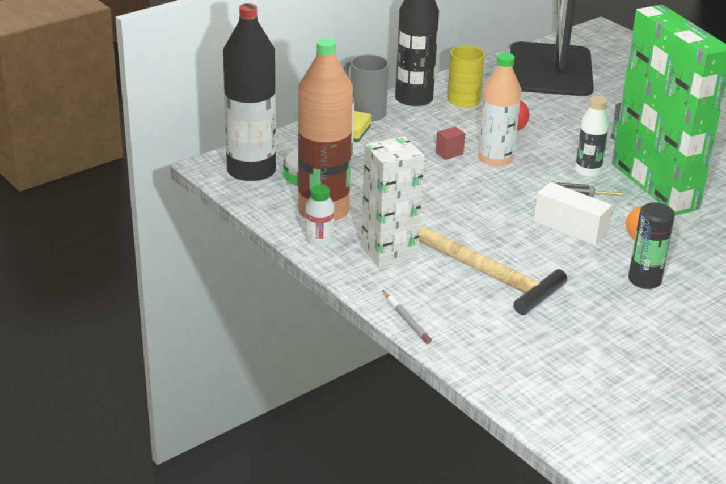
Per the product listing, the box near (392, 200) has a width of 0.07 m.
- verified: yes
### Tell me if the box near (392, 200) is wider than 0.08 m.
No

